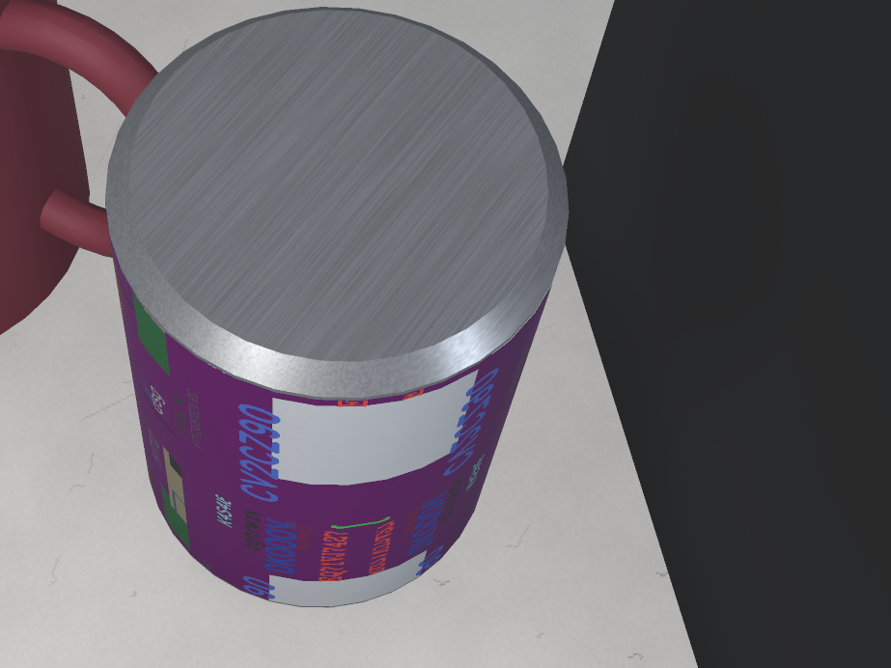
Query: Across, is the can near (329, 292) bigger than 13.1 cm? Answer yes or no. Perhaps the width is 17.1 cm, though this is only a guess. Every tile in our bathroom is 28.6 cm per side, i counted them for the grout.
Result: No
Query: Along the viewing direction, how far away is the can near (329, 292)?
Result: ~23 cm
